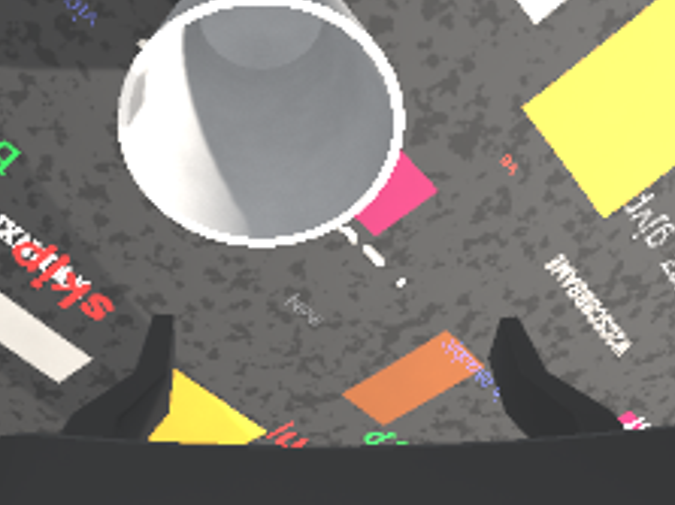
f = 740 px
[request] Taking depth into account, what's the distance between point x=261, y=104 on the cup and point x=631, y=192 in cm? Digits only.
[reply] 21
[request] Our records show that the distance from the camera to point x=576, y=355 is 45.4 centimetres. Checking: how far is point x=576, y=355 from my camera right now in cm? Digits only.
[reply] 45.4
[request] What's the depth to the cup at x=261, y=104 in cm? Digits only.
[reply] 29.5
